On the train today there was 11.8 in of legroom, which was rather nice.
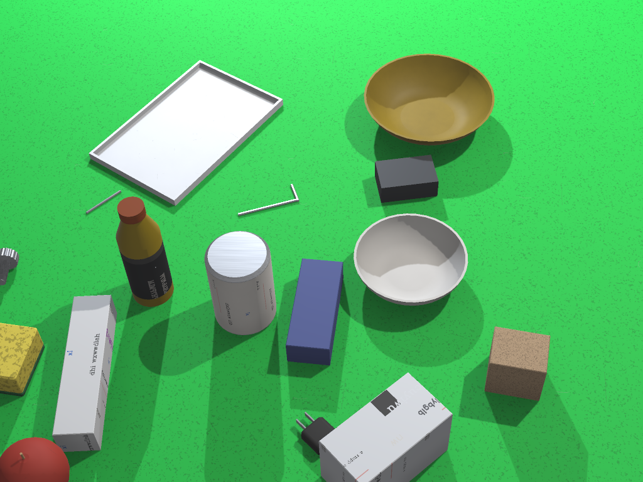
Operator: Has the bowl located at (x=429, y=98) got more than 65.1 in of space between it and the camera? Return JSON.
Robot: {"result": false}
